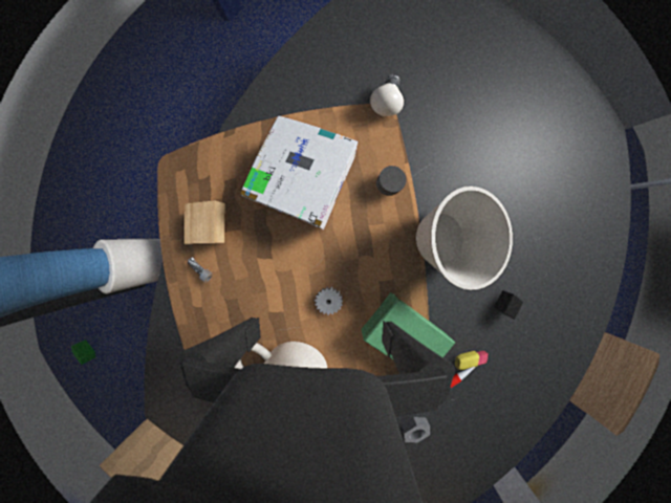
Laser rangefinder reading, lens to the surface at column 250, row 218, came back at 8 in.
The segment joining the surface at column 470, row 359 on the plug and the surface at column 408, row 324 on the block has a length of 4 in.
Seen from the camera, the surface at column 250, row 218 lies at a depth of 8 in.
